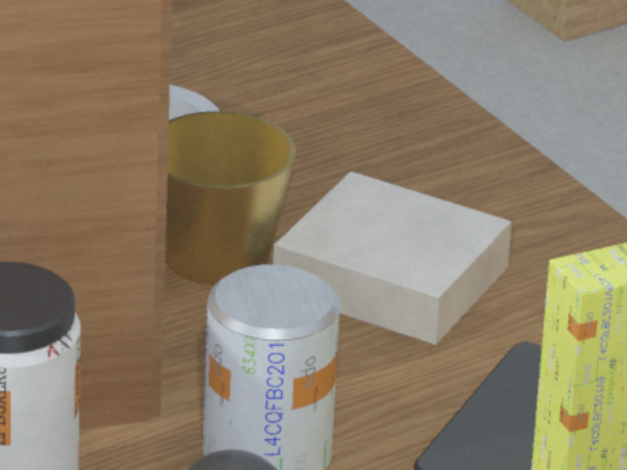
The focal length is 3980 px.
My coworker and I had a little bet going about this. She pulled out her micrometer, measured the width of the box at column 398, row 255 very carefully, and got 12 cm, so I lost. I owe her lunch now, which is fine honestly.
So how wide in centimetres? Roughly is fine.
12
